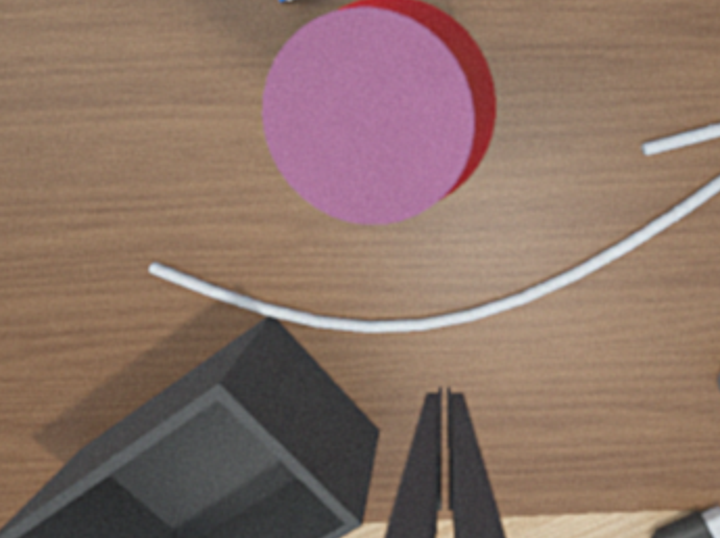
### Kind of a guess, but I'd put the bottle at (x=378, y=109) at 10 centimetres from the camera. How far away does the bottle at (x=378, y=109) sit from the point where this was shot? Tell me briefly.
Looks like 7.1 centimetres.

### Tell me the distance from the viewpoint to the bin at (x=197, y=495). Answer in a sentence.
It's 26.3 centimetres away.

